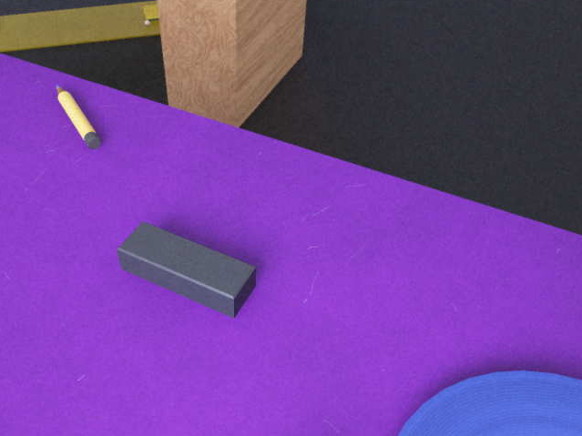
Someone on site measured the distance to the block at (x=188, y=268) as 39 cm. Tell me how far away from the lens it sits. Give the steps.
Depth ≈ 39.0 cm (your figure)
No estimate is needed, so the answer is 39.0 cm.
